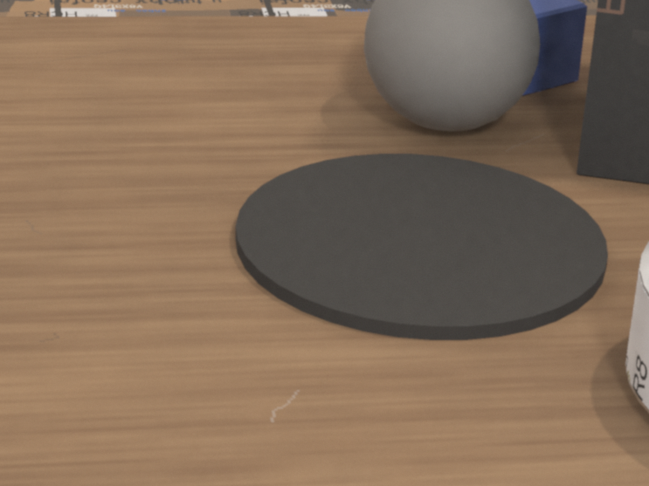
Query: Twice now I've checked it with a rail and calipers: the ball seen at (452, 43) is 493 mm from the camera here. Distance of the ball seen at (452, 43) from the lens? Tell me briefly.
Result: It's 493 mm away.
